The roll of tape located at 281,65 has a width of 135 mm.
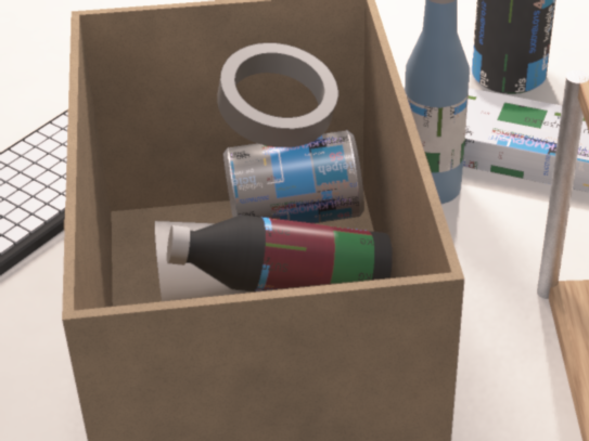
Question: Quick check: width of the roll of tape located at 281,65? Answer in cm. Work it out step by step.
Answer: Physical size = 13.5 cm, as given
No estimate is needed, so the answer is 13.5 cm.
